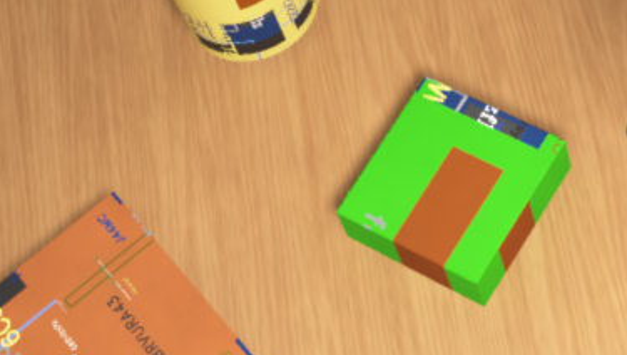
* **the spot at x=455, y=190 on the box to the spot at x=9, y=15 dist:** 27 cm
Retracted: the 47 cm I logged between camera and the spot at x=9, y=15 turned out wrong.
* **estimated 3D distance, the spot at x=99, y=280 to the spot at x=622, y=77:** 27 cm
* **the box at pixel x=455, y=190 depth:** 91 cm
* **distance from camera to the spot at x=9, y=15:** 104 cm
